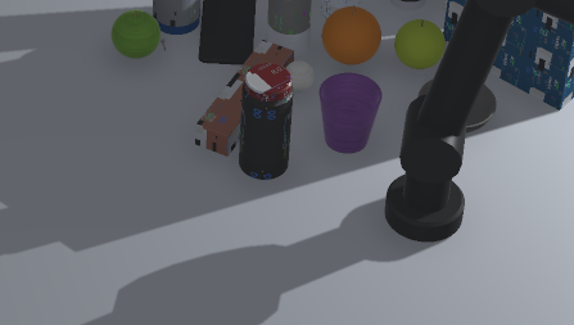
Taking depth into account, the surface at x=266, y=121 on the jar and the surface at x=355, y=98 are 0.18 metres apart.
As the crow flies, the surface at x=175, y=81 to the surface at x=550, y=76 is 0.5 metres.
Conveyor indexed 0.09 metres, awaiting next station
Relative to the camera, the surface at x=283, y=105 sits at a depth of 2.5 metres.
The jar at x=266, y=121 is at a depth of 2.51 metres.
